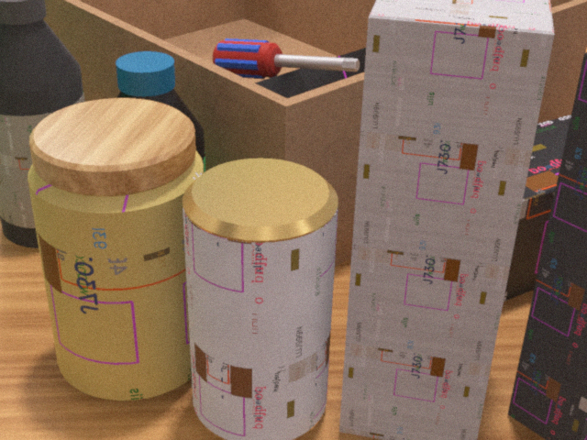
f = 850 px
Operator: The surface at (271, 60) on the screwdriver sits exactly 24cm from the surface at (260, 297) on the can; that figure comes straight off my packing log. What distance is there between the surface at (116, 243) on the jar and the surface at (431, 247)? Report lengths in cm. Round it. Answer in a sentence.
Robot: I get 10cm.
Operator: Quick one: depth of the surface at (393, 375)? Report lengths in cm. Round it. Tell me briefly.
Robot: 28cm from the camera.
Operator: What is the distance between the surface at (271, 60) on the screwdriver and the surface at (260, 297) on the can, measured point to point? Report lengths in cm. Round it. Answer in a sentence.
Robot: I get 24cm.
